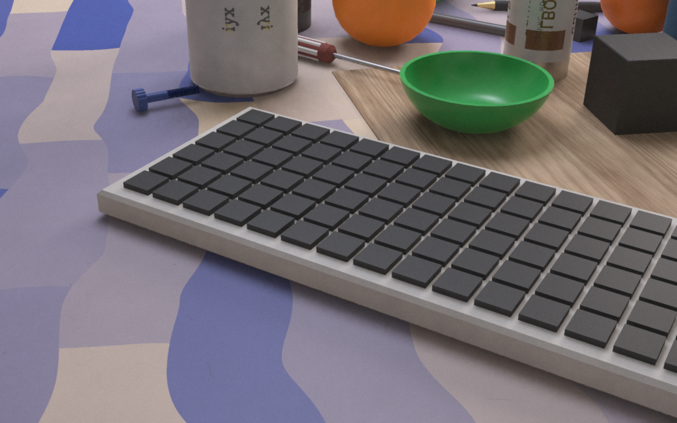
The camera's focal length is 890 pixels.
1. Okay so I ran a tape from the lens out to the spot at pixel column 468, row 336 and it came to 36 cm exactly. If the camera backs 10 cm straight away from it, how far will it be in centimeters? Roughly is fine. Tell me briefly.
That comes to 46 cm.
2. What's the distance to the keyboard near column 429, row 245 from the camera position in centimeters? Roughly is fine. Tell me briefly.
The keyboard near column 429, row 245 sits 40 cm from the camera.
